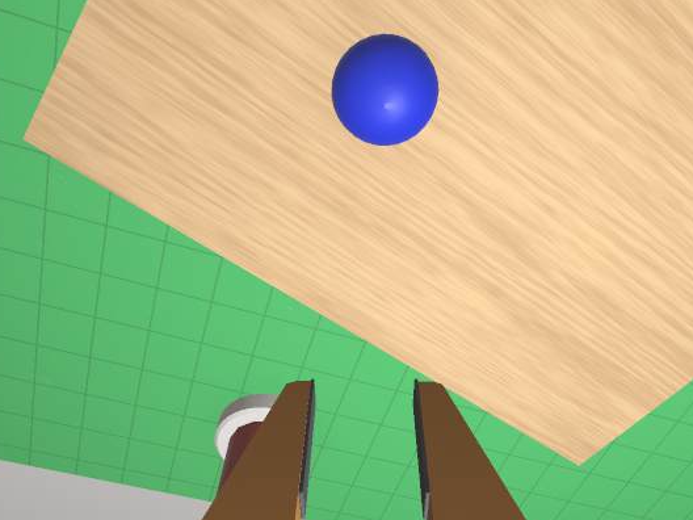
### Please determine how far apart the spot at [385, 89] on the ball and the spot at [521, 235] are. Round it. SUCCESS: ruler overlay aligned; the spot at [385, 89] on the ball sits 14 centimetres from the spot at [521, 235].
14 centimetres

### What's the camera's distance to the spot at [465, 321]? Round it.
Roughly 38 centimetres

